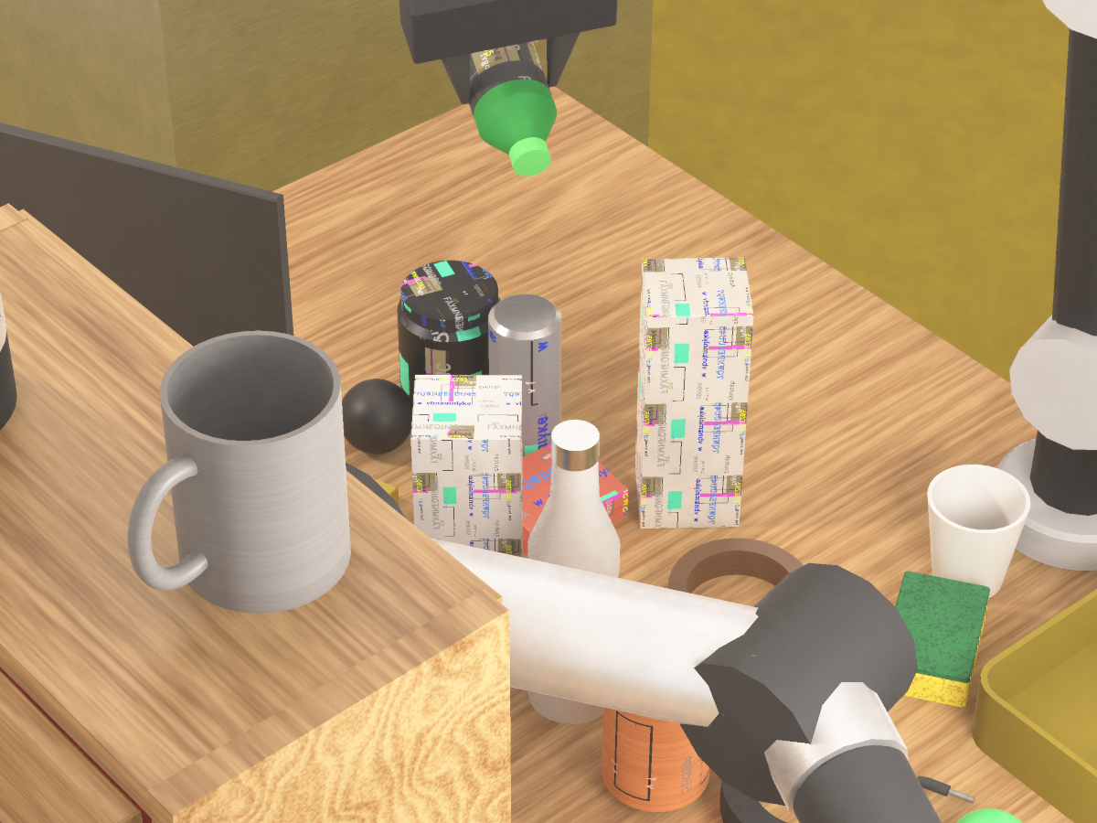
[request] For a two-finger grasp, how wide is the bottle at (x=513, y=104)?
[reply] 0.2 ft
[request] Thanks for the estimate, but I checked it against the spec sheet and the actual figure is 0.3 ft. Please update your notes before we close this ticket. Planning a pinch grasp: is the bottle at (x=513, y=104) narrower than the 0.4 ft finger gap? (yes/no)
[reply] yes
